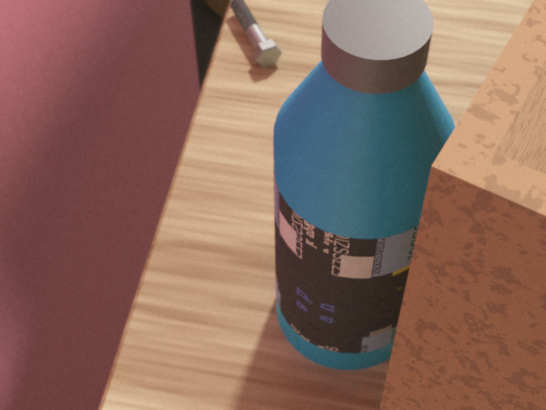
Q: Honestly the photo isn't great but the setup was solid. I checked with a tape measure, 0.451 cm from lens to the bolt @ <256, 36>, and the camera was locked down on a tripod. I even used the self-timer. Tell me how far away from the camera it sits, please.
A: About 0.451m, going by the photo. Is 0.451 cm a typo?
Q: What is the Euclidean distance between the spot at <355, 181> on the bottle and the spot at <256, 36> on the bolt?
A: They're about 0.206m apart.
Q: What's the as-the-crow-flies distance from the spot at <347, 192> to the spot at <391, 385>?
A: roughly 0.078m
